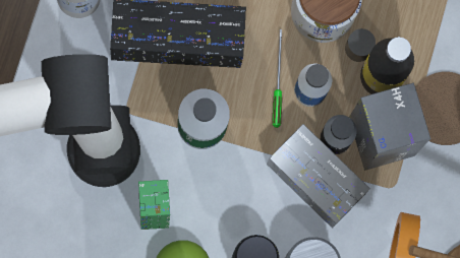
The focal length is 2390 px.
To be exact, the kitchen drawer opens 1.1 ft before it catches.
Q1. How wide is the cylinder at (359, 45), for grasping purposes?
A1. Probably around 0.1 ft.

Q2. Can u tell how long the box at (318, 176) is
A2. Around 0.4 ft long.

